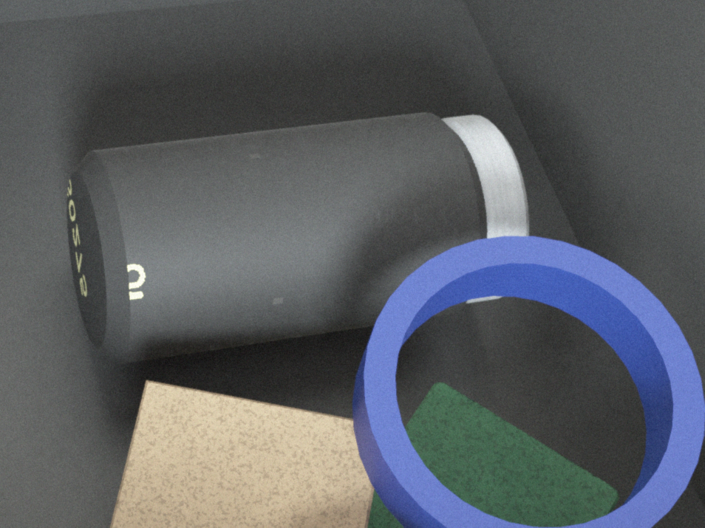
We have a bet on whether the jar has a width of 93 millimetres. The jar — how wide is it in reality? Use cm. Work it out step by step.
Distance ≈ 49.9 cm
Edges: (285, 128), (312, 334)
Size in pixels = sqrt((312 - 285)^2 + (334 - 128)^2) = 208 px
Focal length ≈ 1530 px
True size = distance * size in pixels / focal length = 49.9 * 208 / 1530 = 6.8 cm
